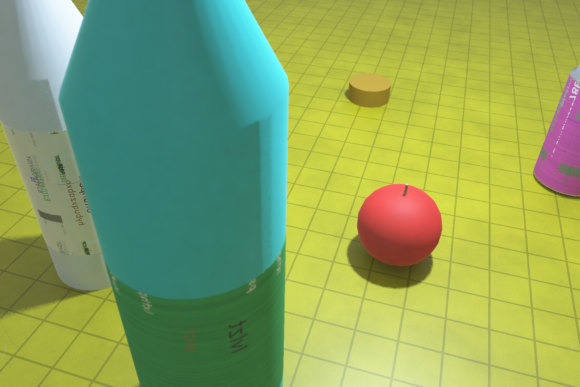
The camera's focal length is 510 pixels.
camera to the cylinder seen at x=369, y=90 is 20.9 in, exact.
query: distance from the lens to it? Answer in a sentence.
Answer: The cylinder seen at x=369, y=90 is at a depth of 20.9 in.
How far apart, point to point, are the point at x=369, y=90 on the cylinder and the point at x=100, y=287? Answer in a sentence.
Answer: The vector from the point at x=369, y=90 on the cylinder to the point at x=100, y=287 has a length of 13 in.
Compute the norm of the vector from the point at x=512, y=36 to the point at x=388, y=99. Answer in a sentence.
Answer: The point at x=512, y=36 and the point at x=388, y=99 are 11.3 in apart.
